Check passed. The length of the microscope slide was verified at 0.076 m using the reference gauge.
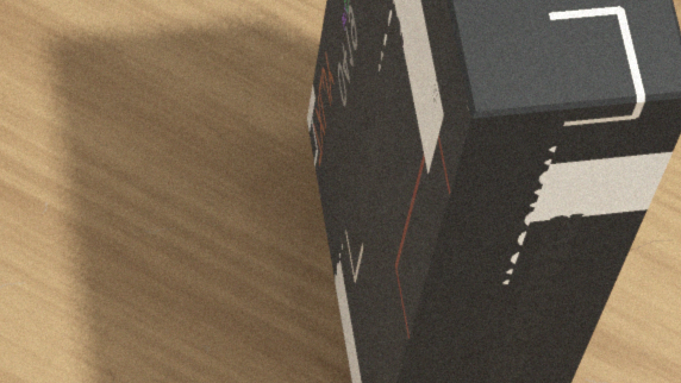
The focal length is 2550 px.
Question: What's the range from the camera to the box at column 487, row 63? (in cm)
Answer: 41.1 centimeters

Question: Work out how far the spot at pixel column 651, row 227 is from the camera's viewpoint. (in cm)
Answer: 58.8 centimeters

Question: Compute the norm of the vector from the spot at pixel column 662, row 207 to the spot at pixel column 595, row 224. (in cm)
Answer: 14.2 centimeters

